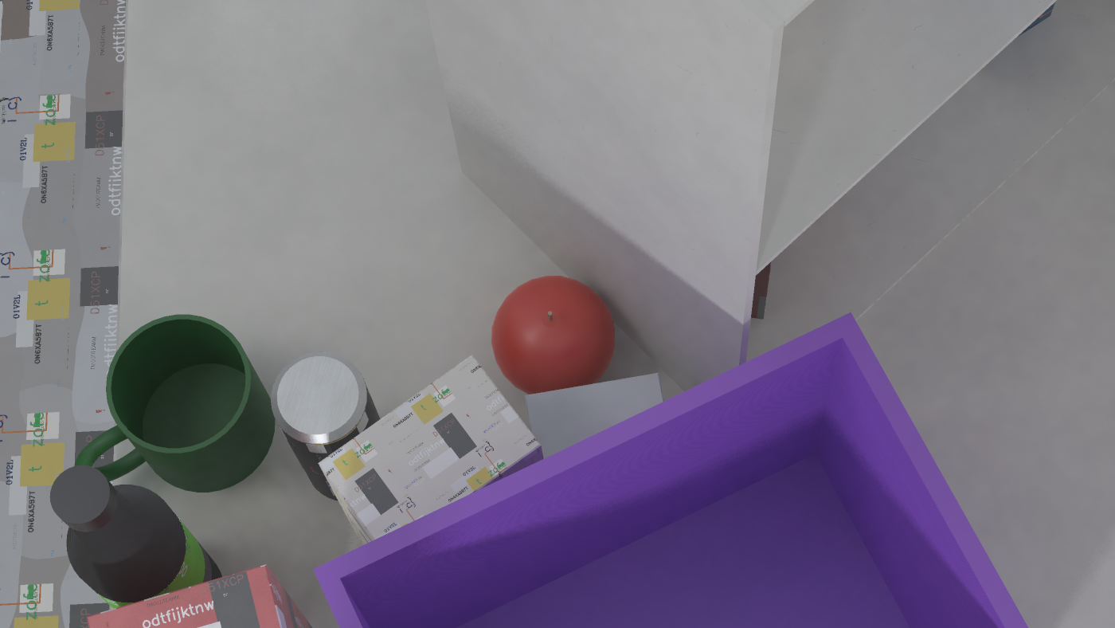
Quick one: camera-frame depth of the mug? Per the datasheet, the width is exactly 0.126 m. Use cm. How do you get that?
True size = 12.6 cm (given)
Opposite edges: (106, 381), (271, 440)
Size in pixels = sqrt((271 - 106)**2 + (440 - 381)**2) = 175 px
Focal length ~ 2260 px
Depth = focal length * true size / size in pixels = 2260 * 12.6 / 175 = 162.7 cm
